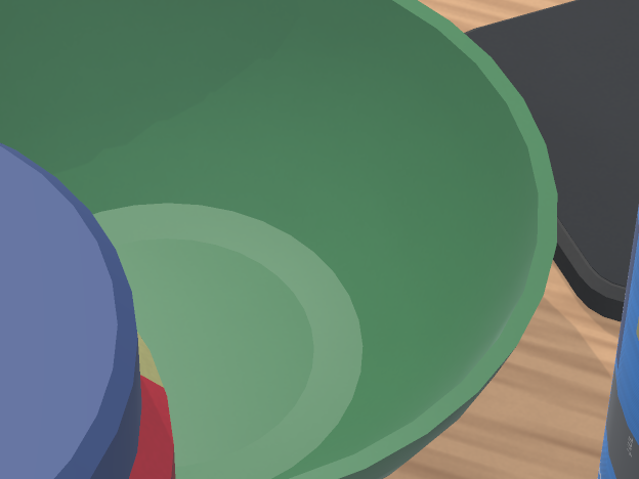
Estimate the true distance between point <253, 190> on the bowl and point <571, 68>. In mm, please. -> 65 millimetres
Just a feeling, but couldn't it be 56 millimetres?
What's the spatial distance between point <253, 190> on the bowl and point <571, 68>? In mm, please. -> 65 millimetres
